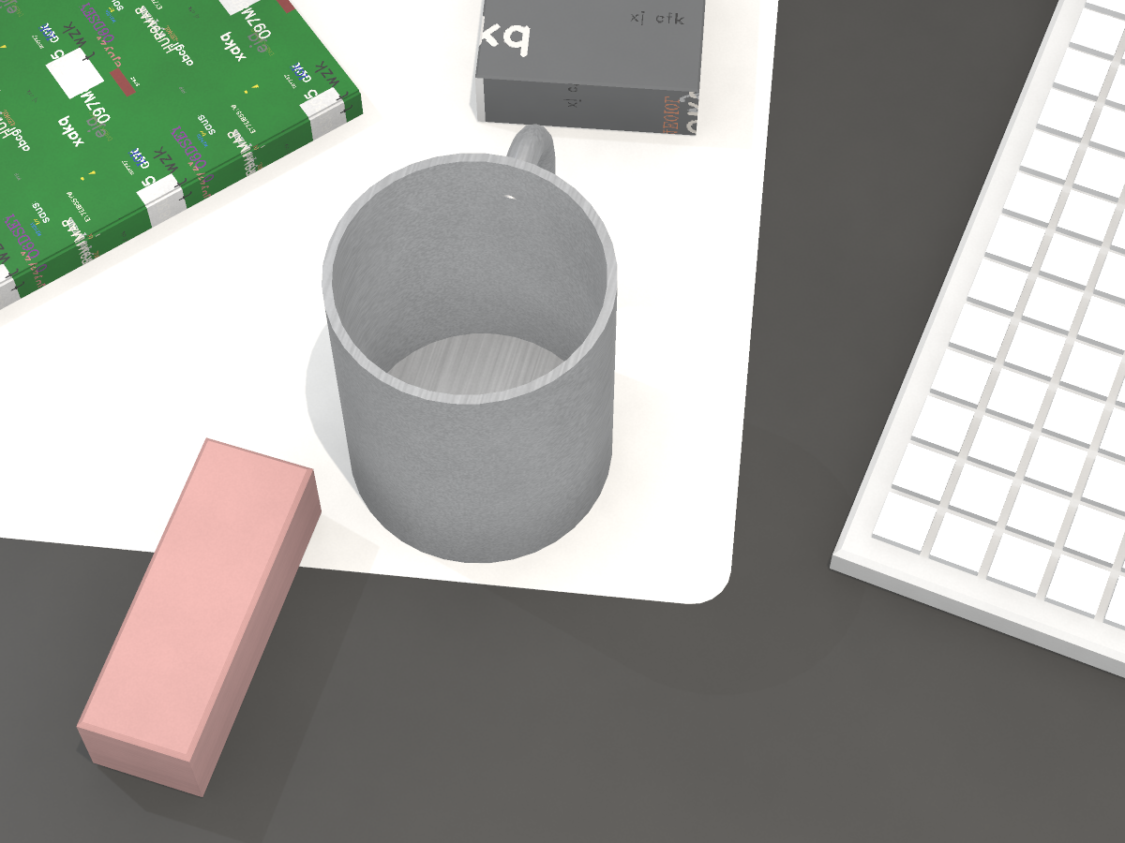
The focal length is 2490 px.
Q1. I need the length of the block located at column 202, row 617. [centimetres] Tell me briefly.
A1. 10.7 centimetres or so.

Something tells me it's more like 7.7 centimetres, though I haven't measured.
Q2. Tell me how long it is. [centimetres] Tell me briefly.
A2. 10.7 centimetres, roughly.

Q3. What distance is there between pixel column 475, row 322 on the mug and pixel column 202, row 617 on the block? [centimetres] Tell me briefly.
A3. approx 14.4 centimetres

